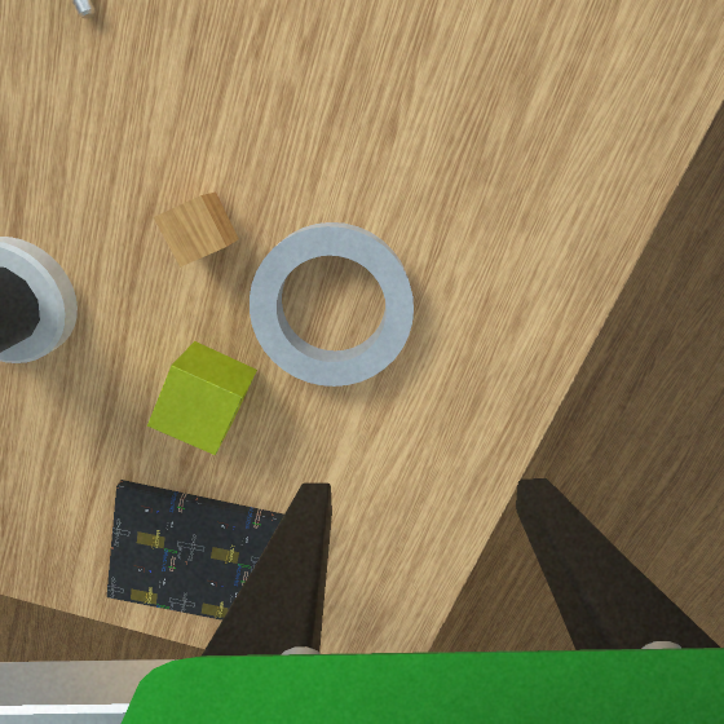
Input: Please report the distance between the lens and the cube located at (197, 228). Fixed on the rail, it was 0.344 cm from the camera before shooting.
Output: That 0.344 cm doesn't fit this picture. I'd estimate 0.344 m.
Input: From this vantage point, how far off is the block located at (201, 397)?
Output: 0.368 m
